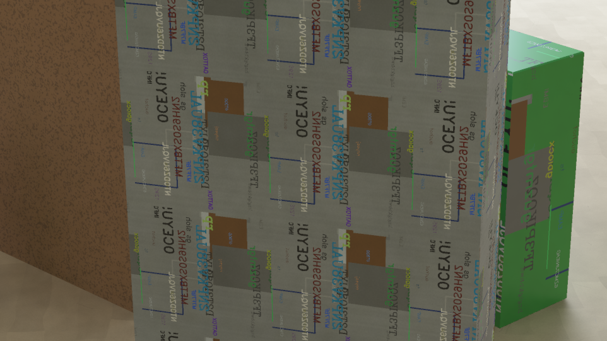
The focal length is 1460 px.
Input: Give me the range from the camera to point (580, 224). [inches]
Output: The range from the camera to point (580, 224) is 41.5 inches.
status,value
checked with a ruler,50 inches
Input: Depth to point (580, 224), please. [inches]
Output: The distance from the camera to point (580, 224) is 50 inches.
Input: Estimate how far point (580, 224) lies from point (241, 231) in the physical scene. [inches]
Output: Measured in 3D, the distance from point (241, 231) to point (580, 224) is 16.2 inches.
